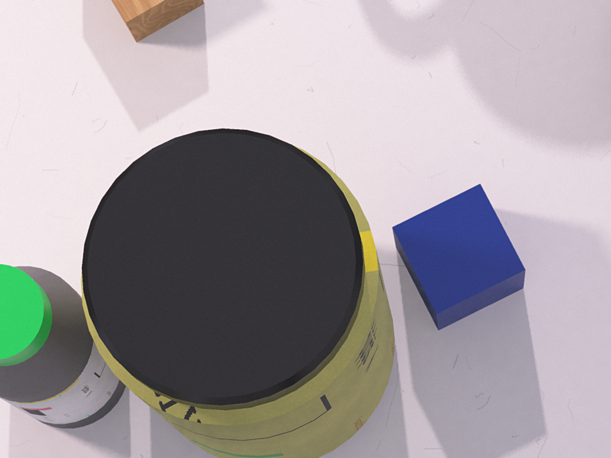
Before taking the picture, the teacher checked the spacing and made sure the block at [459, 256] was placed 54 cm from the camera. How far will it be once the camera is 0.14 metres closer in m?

0.4 metres.

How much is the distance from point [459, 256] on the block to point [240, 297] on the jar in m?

0.102 metres.

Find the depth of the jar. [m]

0.451 metres.

